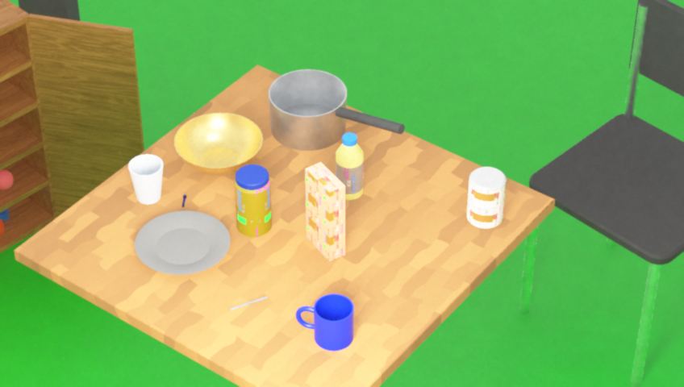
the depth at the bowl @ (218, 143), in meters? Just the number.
3.72
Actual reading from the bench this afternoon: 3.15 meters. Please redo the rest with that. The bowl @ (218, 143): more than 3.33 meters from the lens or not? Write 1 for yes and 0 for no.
0
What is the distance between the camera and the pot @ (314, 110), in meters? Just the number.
3.23
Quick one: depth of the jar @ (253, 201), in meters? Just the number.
2.9
